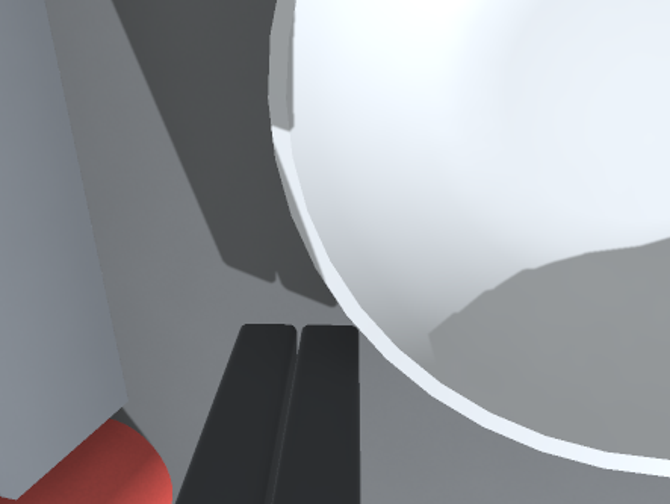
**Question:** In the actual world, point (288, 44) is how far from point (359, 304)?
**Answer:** 4.2 centimetres

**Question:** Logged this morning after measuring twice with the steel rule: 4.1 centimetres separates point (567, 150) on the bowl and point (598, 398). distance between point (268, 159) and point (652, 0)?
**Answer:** 7.4 centimetres

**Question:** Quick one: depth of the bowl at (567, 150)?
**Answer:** 11.1 centimetres

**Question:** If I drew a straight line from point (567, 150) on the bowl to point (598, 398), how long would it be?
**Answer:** 4.1 centimetres

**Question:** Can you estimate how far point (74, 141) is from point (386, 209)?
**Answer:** 7.9 centimetres

